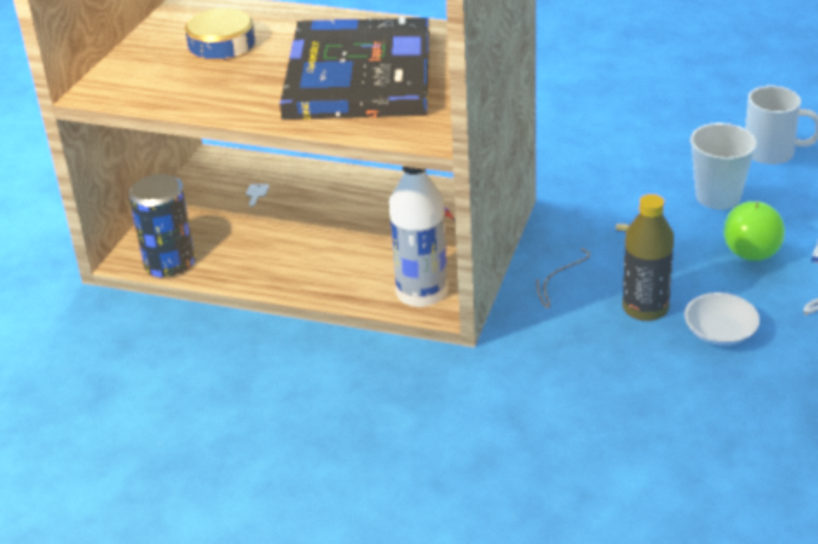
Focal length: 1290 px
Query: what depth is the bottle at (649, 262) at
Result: It's 1.57 m away.
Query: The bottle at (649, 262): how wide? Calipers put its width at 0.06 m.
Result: I'll go with the given 0.06 m.
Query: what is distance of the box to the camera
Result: The depth is 1.64 m.
